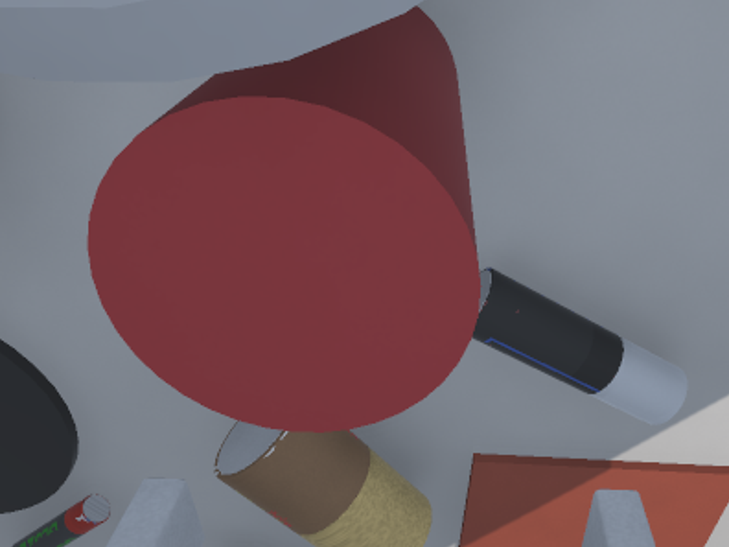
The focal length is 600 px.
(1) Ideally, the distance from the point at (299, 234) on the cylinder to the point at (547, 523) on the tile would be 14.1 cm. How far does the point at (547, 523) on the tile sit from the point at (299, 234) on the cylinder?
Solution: Around 18.2 cm.
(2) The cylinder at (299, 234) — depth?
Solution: The camera is 6.3 cm from the cylinder at (299, 234).
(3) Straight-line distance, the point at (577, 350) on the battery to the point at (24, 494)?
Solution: That's roughly 19 cm.
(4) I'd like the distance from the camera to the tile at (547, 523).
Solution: Approximately 20.2 cm.
